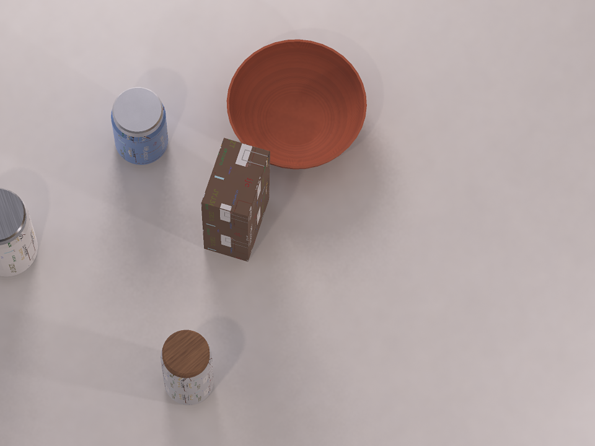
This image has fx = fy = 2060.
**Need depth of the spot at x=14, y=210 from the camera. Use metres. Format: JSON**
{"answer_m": 2.46}

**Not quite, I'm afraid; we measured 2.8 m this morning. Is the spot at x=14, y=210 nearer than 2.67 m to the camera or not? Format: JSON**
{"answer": false}

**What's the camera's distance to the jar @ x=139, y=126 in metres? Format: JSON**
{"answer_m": 2.87}

